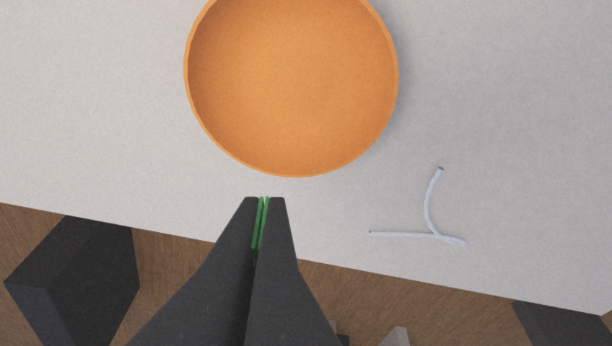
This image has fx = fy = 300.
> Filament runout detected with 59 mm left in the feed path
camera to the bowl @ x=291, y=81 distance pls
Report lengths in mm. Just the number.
259
